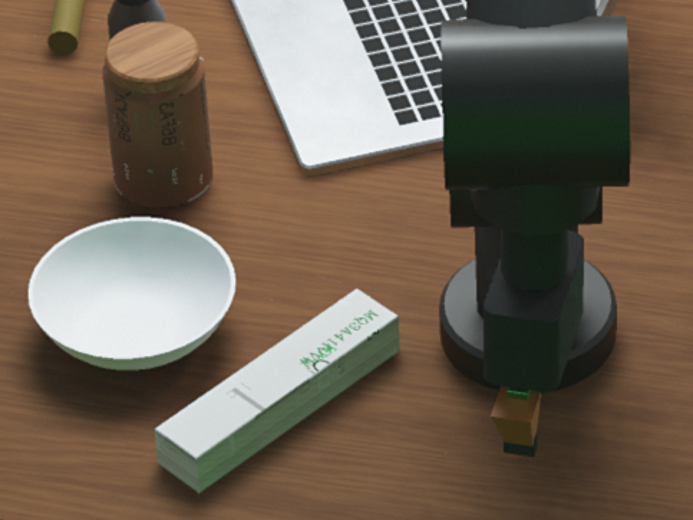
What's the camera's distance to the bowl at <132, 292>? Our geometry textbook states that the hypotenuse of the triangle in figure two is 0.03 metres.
The depth of the bowl at <132, 292> is 3.15 metres.
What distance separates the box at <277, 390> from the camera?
The distance from the camera to the box at <277, 390> is 3.02 metres.
